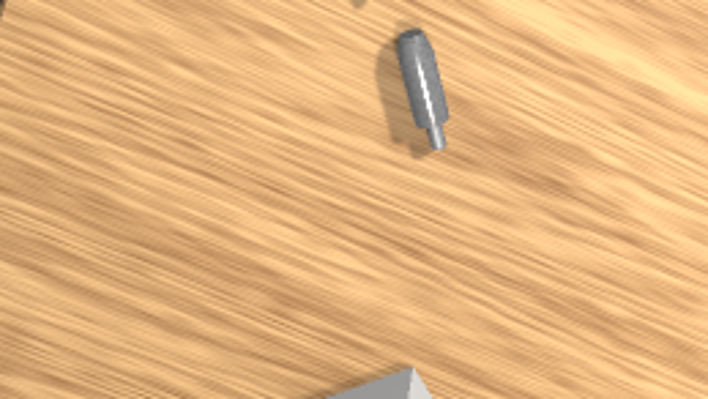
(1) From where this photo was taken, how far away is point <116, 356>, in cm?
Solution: around 44.1 centimetres
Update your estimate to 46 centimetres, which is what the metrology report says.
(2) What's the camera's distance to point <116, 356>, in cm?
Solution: 46 centimetres
